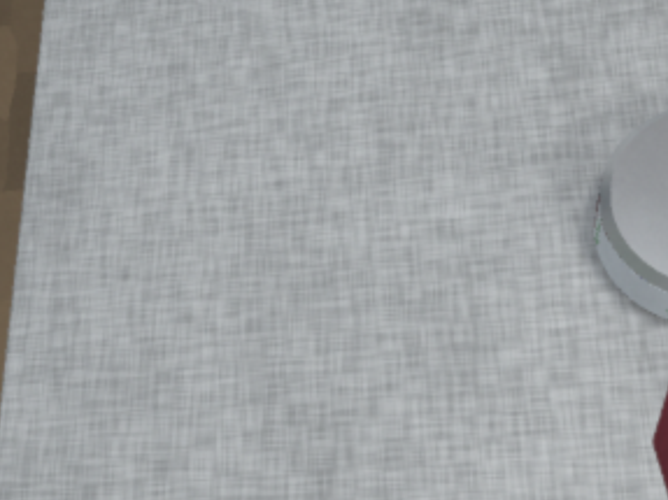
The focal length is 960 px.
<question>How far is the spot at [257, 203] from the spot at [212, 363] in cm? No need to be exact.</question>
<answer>8</answer>
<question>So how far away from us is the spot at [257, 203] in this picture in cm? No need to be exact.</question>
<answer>44</answer>
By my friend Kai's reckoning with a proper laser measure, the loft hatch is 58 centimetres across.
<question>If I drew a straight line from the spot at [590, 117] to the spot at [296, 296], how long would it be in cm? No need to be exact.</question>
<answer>15</answer>
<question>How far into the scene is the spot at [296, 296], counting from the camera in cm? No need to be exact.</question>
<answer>42</answer>
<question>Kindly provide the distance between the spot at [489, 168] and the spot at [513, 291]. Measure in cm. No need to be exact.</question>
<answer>6</answer>
